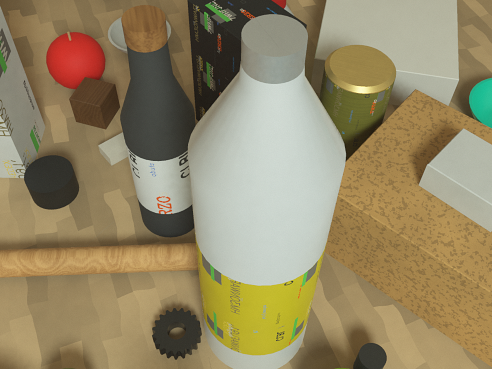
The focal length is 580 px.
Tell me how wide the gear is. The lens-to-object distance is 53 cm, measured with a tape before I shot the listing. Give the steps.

Depth: about 53.0 cm (as stated)
Endpoints: (152, 338), (201, 328)
Size in pixels = sqrt((201 - 152)^2 + (338 - 328)^2) = 50 px
Physical size = depth * size in pixels / focal length = 53.0 * 50 / 580 = 4.6 cm
